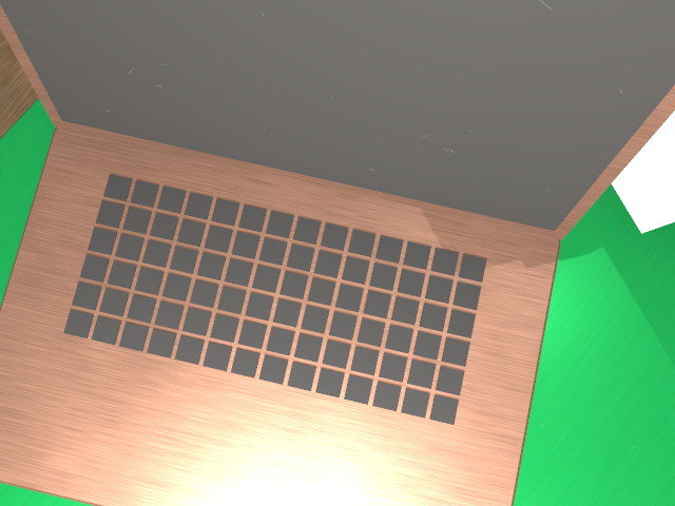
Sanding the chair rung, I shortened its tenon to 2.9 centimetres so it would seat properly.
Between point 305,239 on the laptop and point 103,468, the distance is 19.6 centimetres.
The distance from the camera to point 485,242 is 41.6 centimetres.
